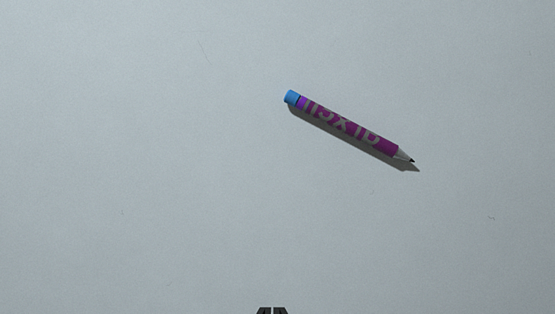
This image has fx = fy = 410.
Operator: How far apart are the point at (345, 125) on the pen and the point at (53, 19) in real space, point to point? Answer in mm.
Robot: 218
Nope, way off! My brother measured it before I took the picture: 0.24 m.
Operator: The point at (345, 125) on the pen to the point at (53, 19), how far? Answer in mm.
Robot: 240
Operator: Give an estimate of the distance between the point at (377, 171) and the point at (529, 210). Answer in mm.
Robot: 110
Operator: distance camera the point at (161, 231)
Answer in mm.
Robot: 312
